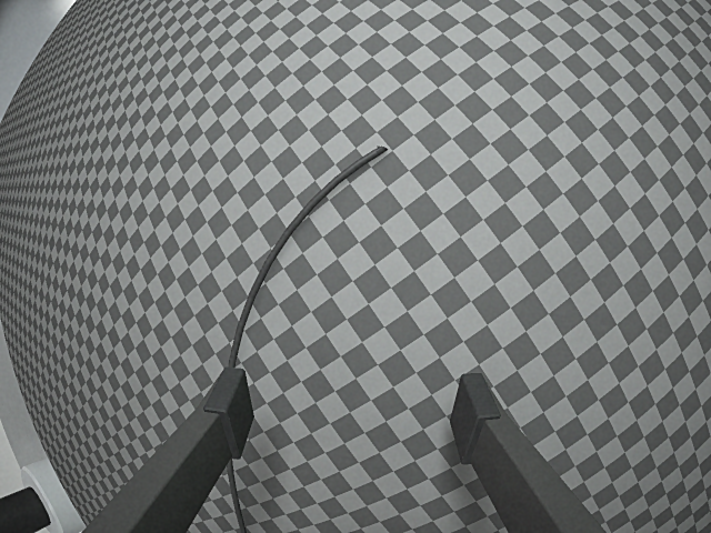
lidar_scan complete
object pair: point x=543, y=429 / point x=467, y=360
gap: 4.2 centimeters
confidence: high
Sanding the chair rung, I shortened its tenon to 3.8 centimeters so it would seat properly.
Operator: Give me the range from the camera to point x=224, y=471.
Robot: around 14.2 centimeters
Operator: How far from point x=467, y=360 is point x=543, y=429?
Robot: 4.2 centimeters
